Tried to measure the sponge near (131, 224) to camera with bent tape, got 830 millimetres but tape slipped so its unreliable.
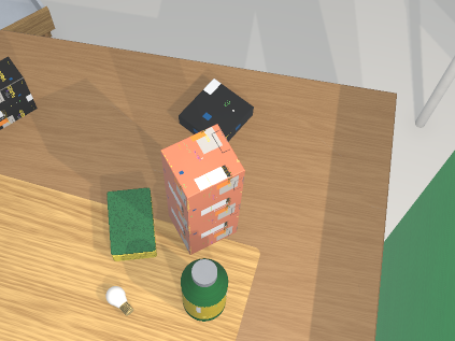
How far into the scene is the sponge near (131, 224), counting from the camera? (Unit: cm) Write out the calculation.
Real size ~ 6.0 cm
Endpoints: (108, 226), (153, 222)
Size in the image = sqrt((153 - 108)**2 + (226 - 222)**2) = 45 px
Focal length ~ 700 px
Depth = focal length * real size / size in the image = 700 * 6.0 / 45 = 93.3 cm
